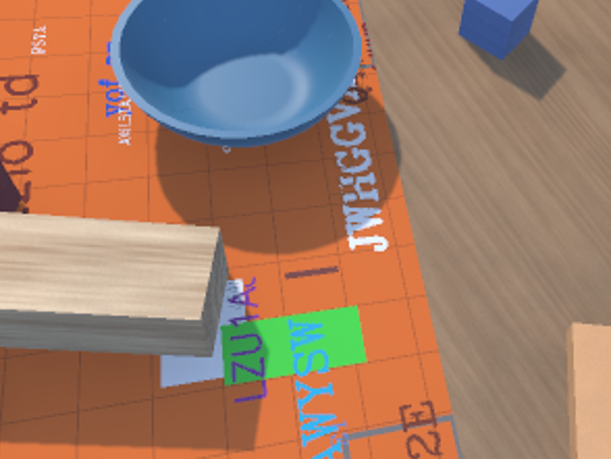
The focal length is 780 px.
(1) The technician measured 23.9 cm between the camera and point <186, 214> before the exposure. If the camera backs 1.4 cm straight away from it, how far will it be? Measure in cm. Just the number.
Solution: 25.3
